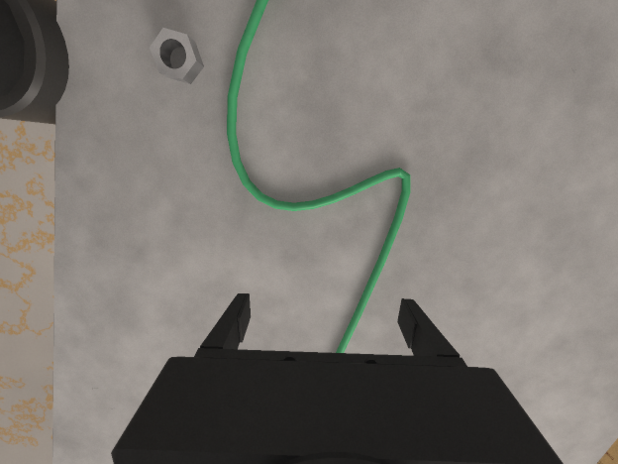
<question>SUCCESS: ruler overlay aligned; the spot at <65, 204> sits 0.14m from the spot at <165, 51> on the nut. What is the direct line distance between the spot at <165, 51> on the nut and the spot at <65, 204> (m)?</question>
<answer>0.14m</answer>
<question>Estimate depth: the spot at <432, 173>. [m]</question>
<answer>0.202m</answer>
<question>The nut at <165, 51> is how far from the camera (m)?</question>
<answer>0.173m</answer>
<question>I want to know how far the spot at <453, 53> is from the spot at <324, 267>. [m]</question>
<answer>0.176m</answer>
